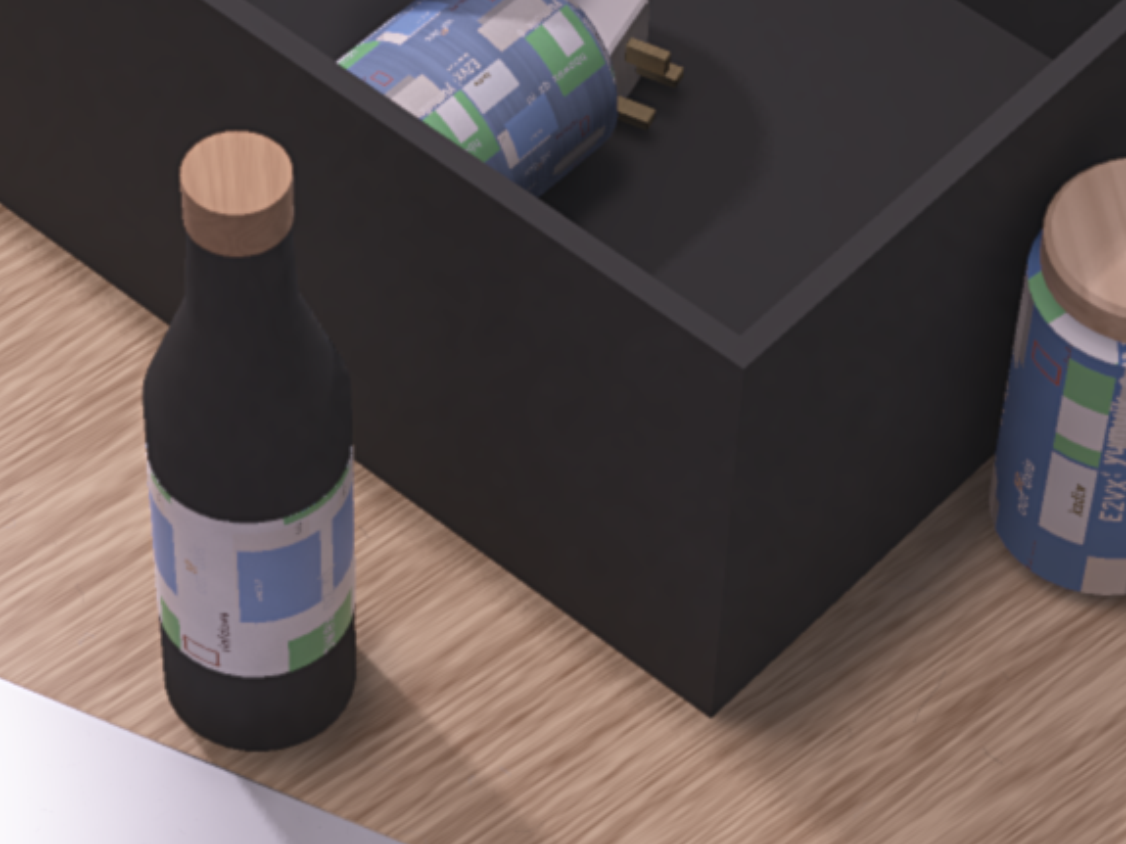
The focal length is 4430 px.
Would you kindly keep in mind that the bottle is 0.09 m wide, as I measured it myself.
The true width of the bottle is 0.09 m.
